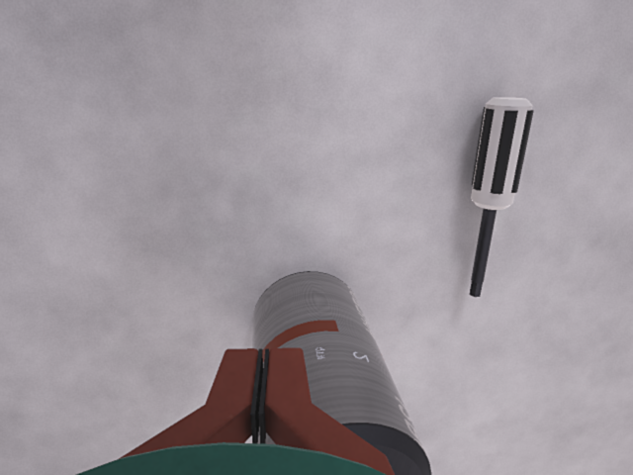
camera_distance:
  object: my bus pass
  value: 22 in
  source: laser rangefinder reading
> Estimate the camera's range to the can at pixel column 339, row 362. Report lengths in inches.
6.6
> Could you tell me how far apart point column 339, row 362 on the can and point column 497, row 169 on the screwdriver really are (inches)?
5.1
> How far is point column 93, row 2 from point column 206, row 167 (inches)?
3.4
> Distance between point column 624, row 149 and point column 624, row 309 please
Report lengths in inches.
4.6
